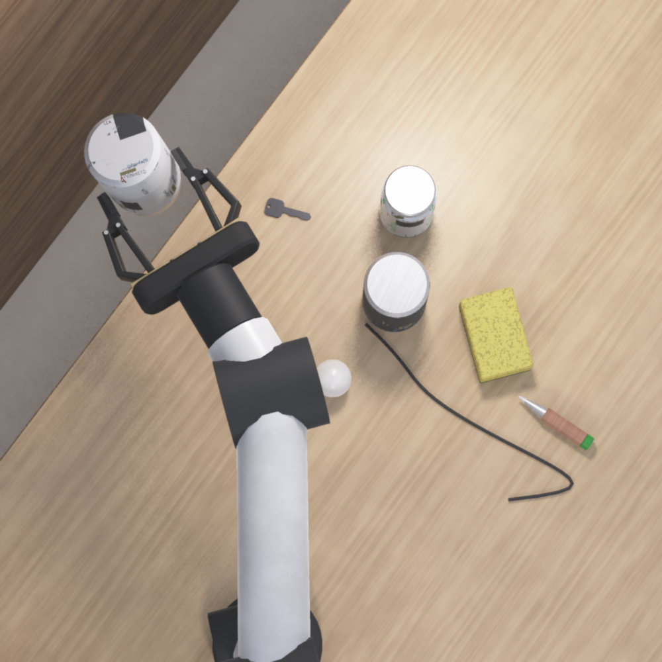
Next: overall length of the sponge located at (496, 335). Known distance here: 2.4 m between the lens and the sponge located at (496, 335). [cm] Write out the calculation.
Depth = 240.0 cm (given)
Endpoints: (484, 293), (507, 376)
Size in the image = √((507 - 484)² + (376 - 293)²) = 86 px
Focal length ≈ 2140 px
True size = depth × size in the image / focal length = 240.0 × 86 / 2140 = 9.6 cm
